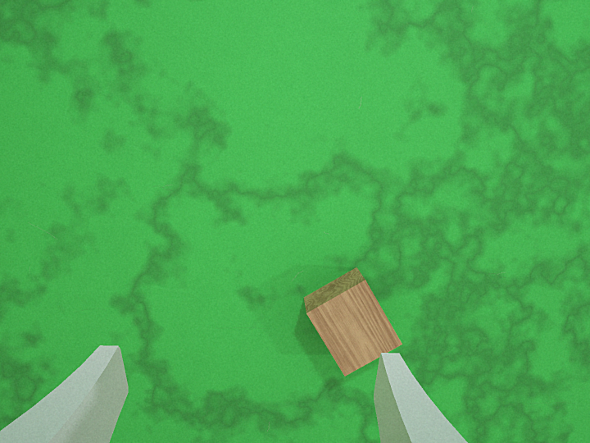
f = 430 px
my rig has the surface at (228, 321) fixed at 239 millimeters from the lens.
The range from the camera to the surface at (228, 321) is 239 millimeters.
